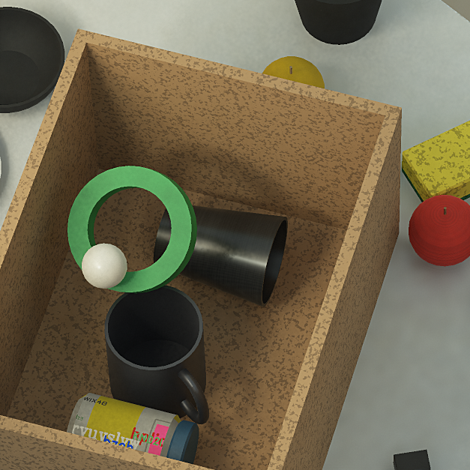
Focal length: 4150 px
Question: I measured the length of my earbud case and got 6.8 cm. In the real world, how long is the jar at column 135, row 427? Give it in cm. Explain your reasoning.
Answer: Depth ≈ 367.4 cm
Endpoints: (72, 411), (197, 442)
Size in pixels = √((197 - 72)² + (442 - 411)²) = 129 px
Actual size = depth · size in pixels / focal length = 367.4 · 129 / 4150 = 11.4 cm
